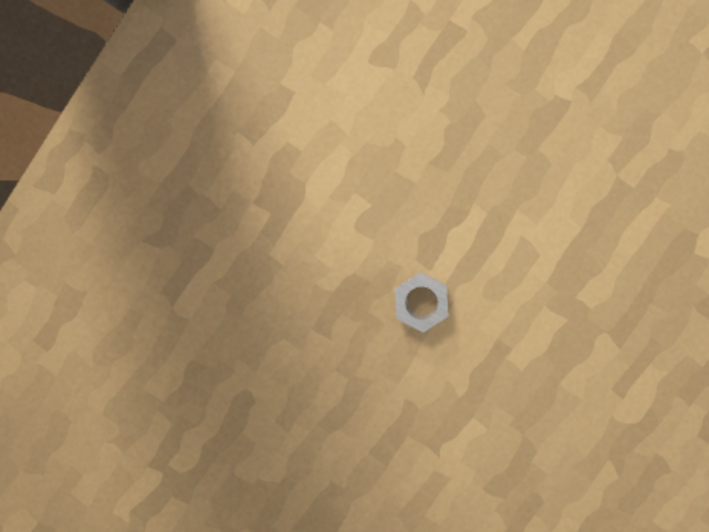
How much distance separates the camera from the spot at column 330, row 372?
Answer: 0.37 m
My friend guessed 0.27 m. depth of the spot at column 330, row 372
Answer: 0.37 m
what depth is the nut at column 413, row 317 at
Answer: 0.342 m
